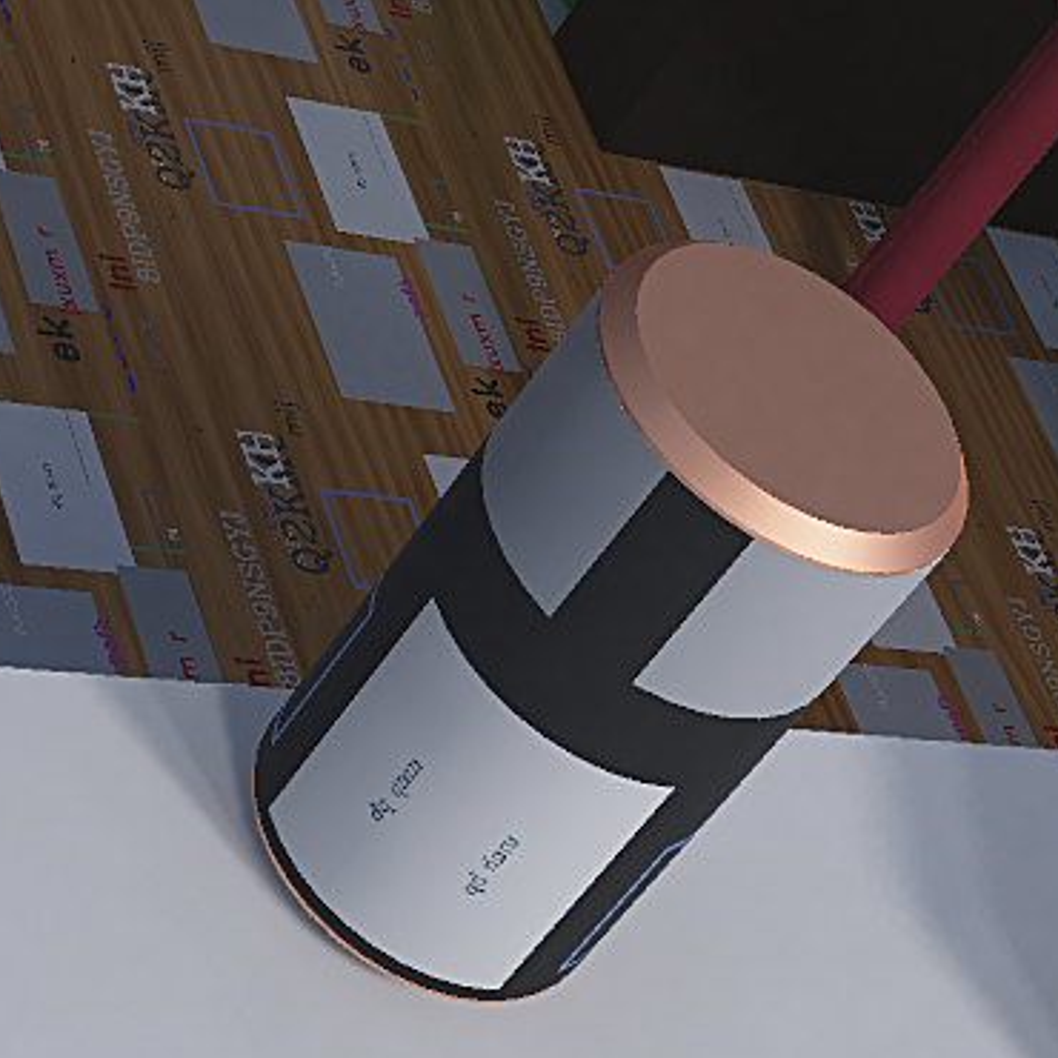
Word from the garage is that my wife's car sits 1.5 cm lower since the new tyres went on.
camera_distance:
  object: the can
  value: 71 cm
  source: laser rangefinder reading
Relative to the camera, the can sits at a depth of 71 cm.
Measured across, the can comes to 8 cm.
